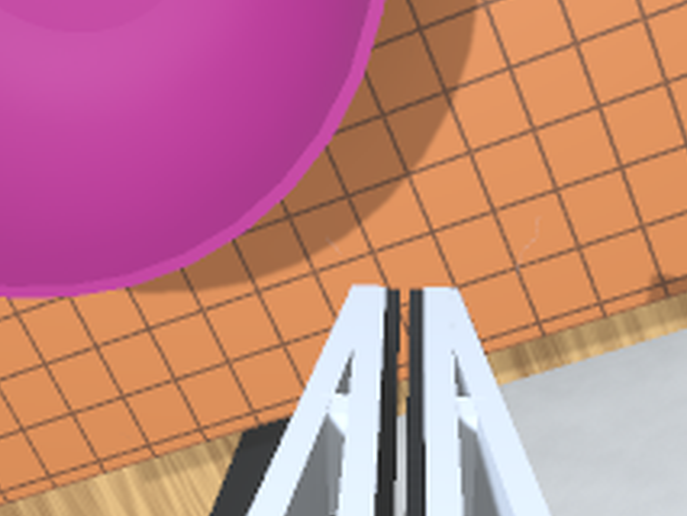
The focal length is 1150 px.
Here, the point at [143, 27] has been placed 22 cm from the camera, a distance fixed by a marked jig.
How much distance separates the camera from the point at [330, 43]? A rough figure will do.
19 cm

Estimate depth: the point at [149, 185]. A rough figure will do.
21 cm

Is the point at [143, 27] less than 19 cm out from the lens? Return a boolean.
False

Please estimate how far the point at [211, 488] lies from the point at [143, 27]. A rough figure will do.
66 cm

